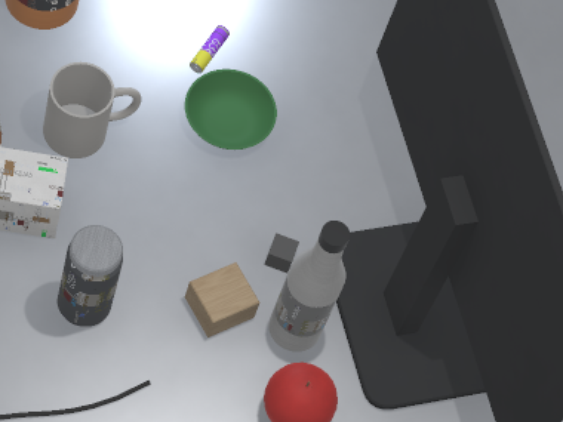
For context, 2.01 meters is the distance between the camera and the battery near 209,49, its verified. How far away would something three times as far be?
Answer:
That would be 6.03 meters.
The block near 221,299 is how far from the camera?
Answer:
1.87 meters from the camera.
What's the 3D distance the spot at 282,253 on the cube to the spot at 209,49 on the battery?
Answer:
Straight line: 0.22 meters.
